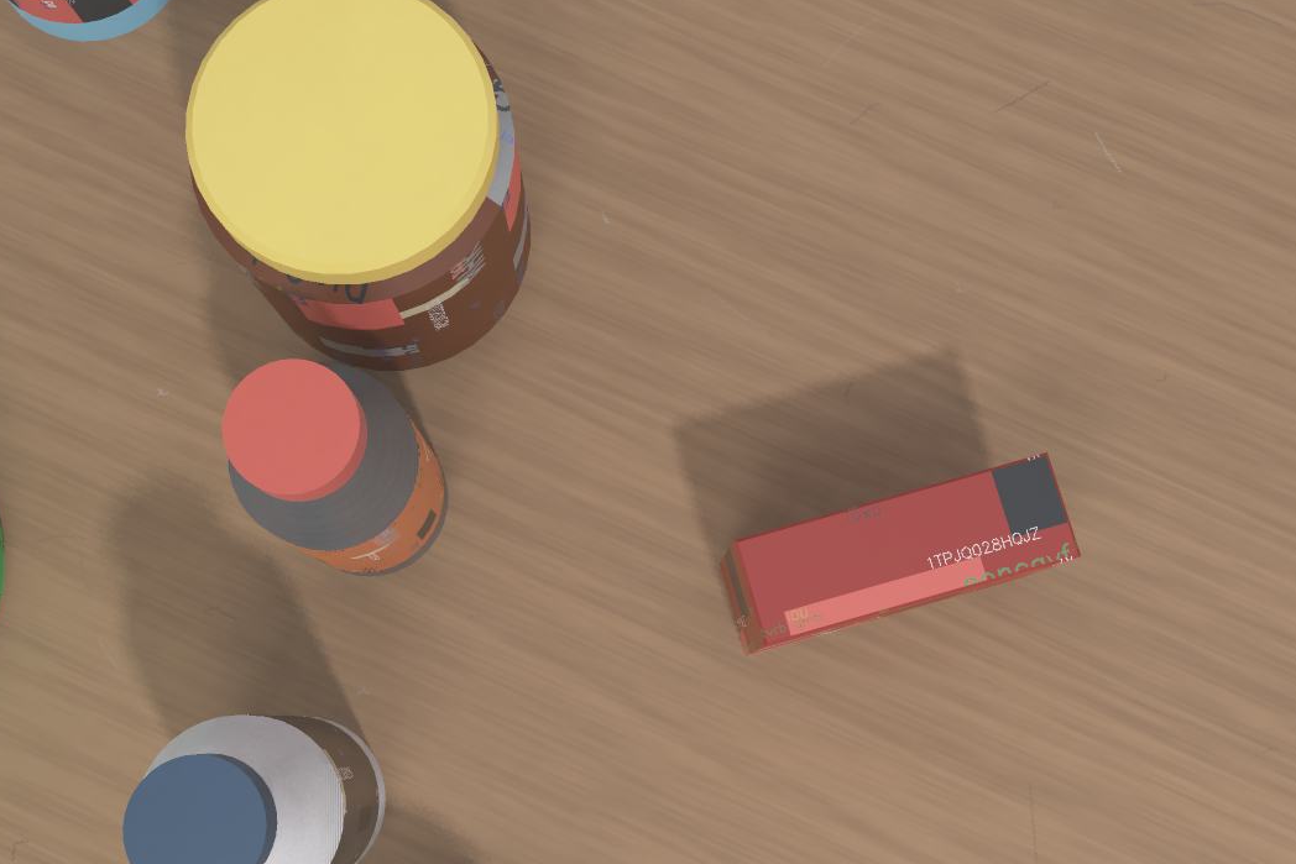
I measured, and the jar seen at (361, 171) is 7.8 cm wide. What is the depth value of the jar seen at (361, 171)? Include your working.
True span ≈ 7.8 cm, as given
Opposite edges: (245, 271), (493, 66)
Apparent span = √((493 - 245)² + (271 - 66)²) = 322 px
Focal length ≈ 1890 px
Distance from the camera = focal length × true span / apparent span = 1890 × 7.8 / 322 = 45.8 cm
